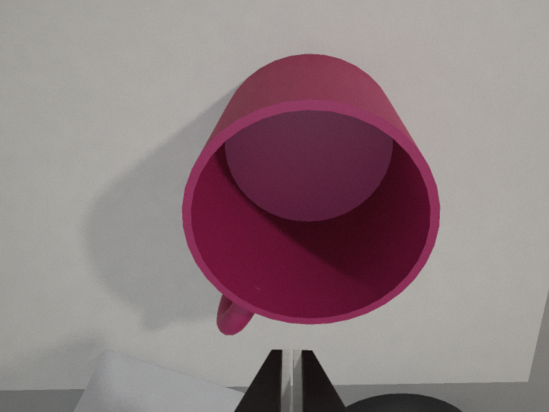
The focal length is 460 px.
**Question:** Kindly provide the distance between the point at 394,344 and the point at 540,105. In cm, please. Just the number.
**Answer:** 15.1

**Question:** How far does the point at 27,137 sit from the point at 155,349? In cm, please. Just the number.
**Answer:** 14.4

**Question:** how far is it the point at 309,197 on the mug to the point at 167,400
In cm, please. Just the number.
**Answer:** 15.1

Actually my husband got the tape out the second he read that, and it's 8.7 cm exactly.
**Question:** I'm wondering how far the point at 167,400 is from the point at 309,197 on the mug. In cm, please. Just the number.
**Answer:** 8.7

